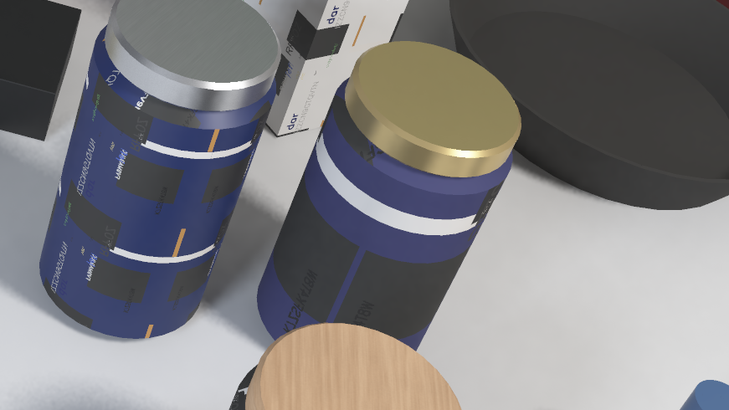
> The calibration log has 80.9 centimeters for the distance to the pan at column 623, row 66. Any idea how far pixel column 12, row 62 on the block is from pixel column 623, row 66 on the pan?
about 35.6 centimeters
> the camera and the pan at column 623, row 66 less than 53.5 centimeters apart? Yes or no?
no
